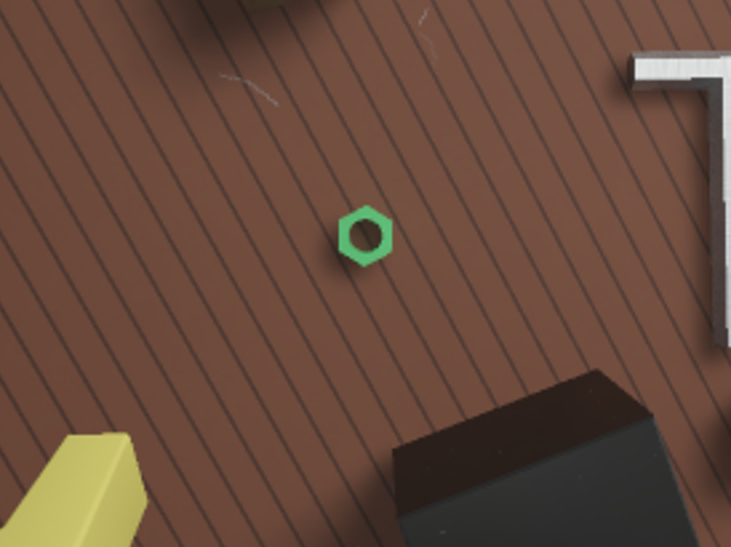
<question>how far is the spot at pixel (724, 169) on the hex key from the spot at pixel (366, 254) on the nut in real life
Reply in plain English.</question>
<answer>It's about 9.2 cm.</answer>
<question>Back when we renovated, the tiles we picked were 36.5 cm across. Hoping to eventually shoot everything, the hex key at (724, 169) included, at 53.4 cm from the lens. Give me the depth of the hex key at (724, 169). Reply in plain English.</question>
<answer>It's 24.7 cm away.</answer>
